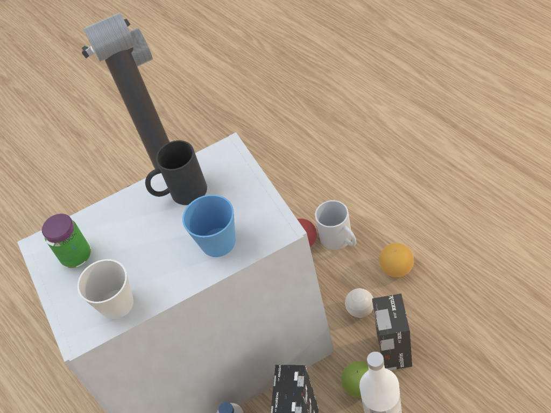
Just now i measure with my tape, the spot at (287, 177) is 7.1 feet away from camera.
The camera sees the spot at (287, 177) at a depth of 7.1 feet.
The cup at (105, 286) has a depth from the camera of 4.8 feet.
